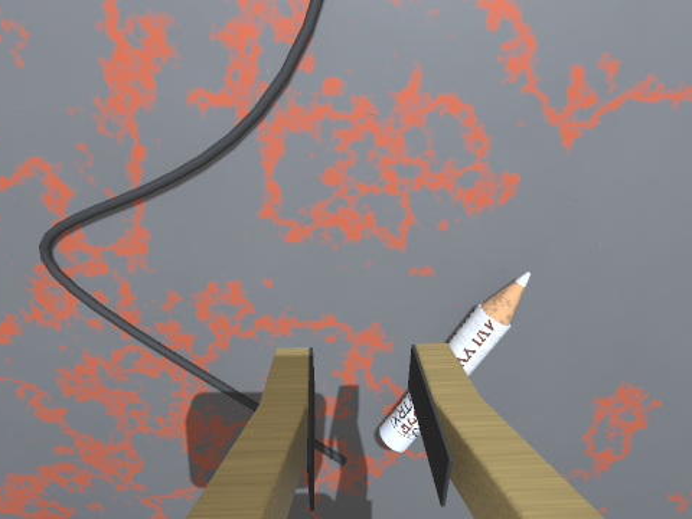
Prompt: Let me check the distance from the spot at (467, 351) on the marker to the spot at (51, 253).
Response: Roughly 0.21 m in a straight line.

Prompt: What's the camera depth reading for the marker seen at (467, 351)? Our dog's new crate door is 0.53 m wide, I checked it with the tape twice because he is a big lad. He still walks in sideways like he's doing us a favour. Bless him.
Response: Maybe 0.2 m.

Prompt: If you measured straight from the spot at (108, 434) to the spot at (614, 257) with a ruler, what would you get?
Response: Straight line: 0.3 m.

